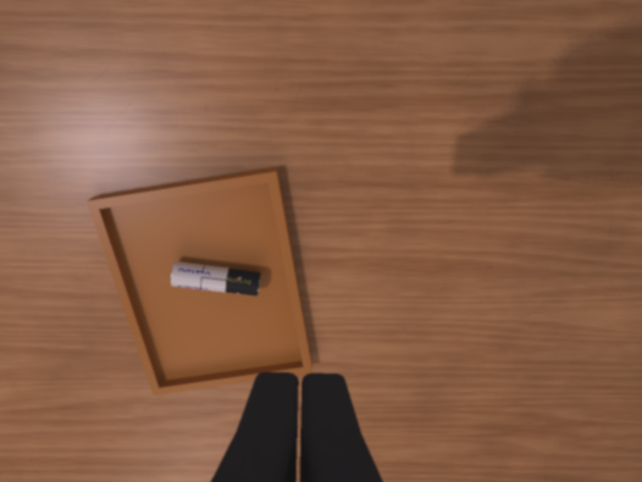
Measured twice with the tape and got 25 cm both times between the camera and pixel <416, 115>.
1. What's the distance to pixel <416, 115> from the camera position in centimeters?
25 cm
